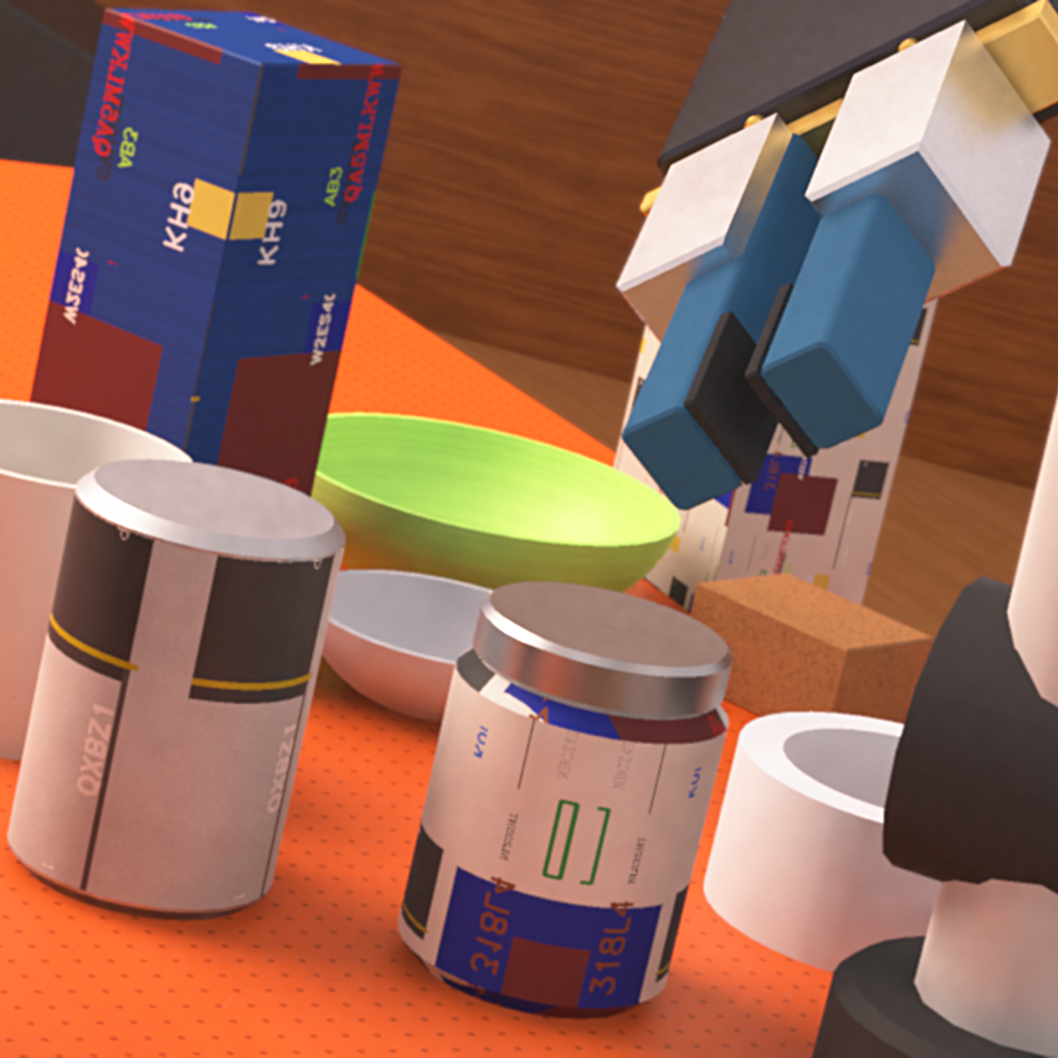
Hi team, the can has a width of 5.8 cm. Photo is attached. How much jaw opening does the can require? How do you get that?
Actual size ≈ 5.8 cm, as given
There's nothing to calculate: the width is 5.8 cm.
